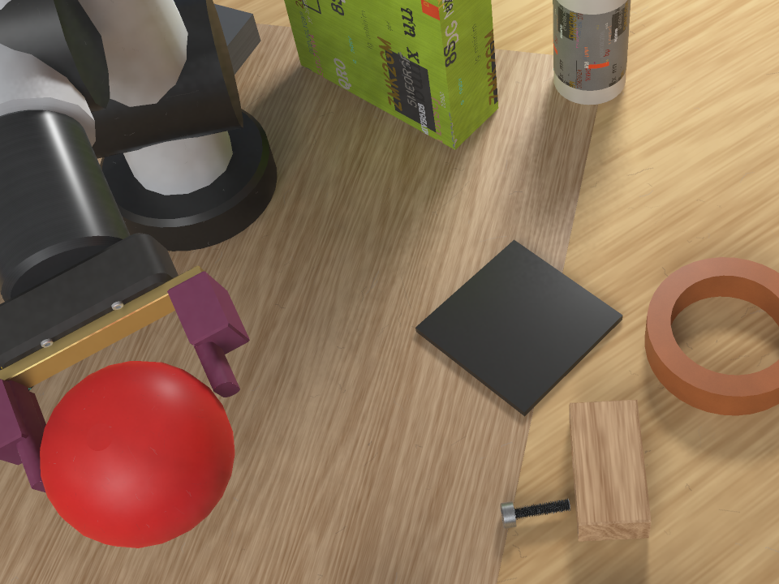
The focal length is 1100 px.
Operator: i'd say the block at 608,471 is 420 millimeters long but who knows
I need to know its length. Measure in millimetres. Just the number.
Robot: 82
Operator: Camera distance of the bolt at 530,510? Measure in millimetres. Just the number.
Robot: 647
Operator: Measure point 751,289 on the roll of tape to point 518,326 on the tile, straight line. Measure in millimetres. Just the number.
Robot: 155
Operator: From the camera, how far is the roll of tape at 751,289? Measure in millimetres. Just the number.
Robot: 728
